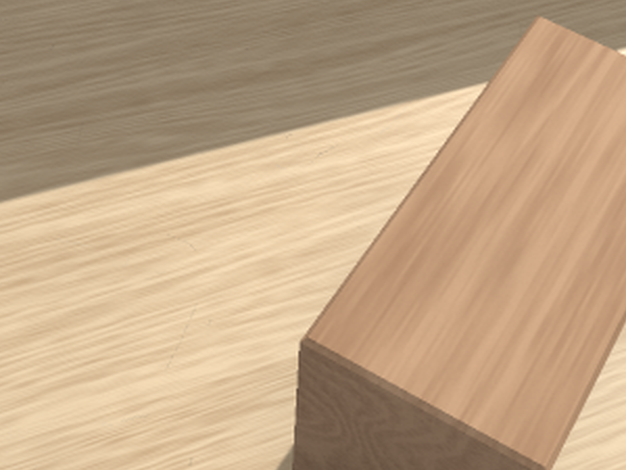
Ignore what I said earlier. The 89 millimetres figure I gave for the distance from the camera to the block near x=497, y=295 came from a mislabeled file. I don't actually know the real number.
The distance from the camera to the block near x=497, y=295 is 242 millimetres.
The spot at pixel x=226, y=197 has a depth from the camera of 358 millimetres.
